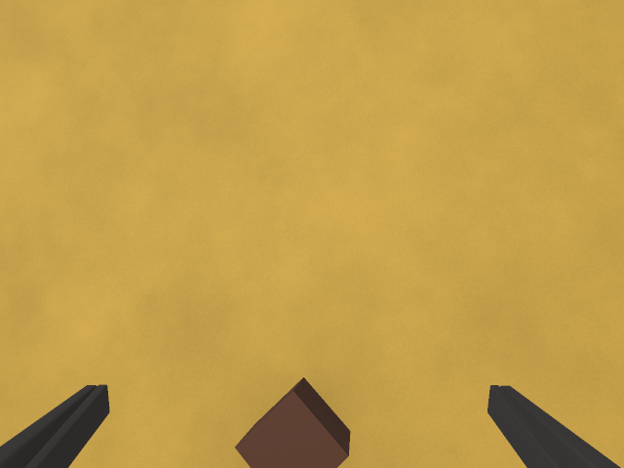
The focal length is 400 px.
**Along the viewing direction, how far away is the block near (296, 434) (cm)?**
13.1 centimeters

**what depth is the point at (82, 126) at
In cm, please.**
19.1 centimeters

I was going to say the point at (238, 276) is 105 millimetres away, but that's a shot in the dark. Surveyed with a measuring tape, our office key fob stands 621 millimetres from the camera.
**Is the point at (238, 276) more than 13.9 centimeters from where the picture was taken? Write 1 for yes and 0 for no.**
1

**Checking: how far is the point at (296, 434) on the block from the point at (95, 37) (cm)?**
20.3 centimeters

